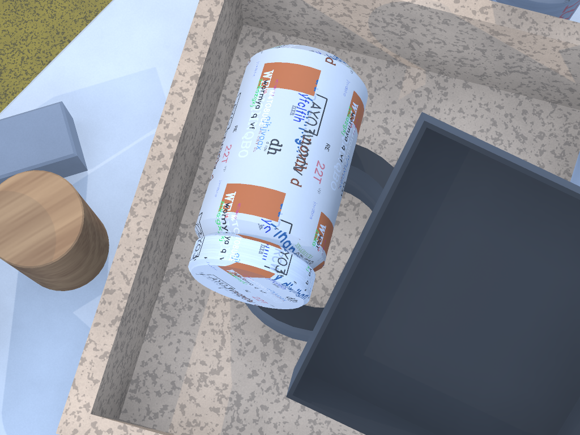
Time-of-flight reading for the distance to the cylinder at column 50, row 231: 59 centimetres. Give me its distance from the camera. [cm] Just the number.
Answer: 59
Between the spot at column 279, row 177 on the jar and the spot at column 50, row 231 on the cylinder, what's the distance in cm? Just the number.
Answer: 16.8
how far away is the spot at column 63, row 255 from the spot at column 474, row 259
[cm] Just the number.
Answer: 26.8
